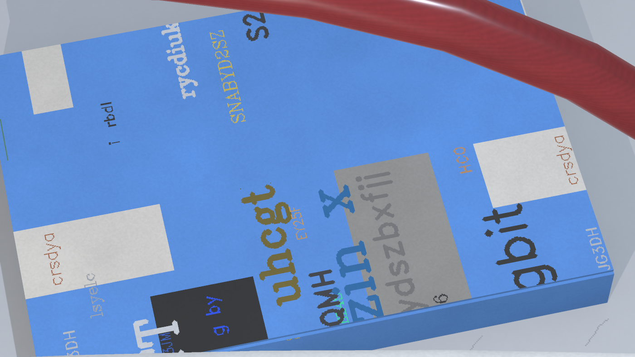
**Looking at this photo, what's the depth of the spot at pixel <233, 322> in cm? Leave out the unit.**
67.8

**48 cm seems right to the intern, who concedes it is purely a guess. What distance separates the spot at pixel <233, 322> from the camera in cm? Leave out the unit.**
67.8

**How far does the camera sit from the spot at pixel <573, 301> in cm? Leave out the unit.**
69.8

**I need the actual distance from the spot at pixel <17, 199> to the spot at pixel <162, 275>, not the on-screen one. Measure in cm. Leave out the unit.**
5.4

